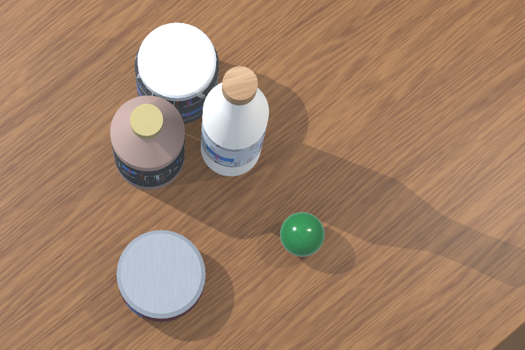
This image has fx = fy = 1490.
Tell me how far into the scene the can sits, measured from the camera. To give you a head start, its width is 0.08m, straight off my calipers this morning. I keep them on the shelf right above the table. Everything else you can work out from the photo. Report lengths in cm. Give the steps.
Physical size ≈ 8.0 cm (your figure)
Endpoints: (117, 276), (204, 276)
Apparent size = 204 − 117 = 87 px
Depth = focal length × physical size / apparent size = 1490 × 8.0 / 87 = 137.0 cm
